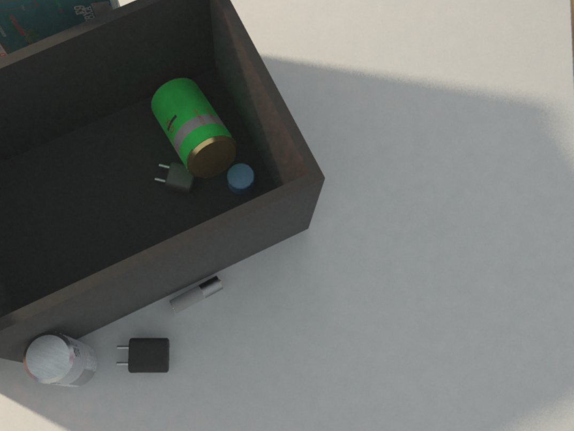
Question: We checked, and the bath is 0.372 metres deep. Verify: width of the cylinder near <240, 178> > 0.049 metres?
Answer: no

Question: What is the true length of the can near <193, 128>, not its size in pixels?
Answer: 0.133 metres or so.

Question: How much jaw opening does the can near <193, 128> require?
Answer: Just about 0.064 metres.

